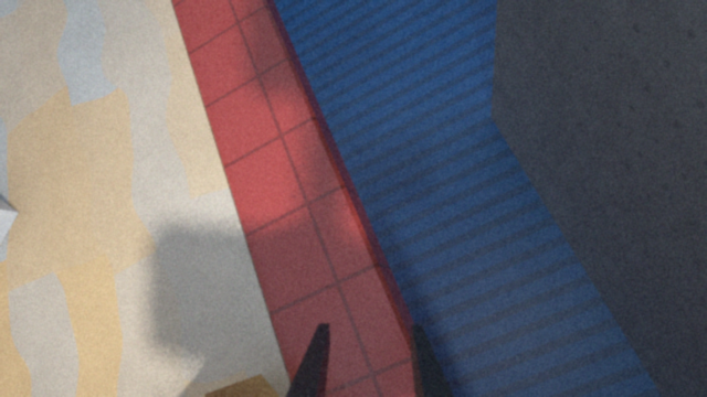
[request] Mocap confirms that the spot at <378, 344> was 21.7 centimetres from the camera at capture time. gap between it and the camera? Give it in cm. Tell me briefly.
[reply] It's 21.7 centimetres away.
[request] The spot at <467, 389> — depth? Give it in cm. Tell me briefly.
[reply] The depth is 106.8 centimetres.
